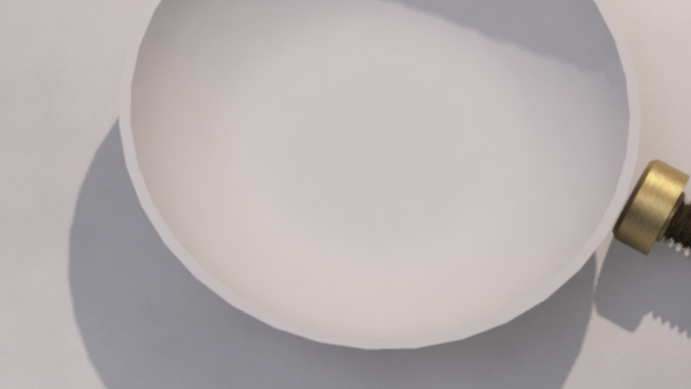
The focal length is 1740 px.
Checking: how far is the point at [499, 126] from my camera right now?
0.493 m, roughly.
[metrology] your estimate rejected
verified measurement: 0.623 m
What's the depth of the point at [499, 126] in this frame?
No need to estimate: it's 0.623 m.
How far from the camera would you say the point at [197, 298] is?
The depth is 0.6 m.
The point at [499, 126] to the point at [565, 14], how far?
0.046 m
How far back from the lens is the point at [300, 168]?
That's 0.614 m.
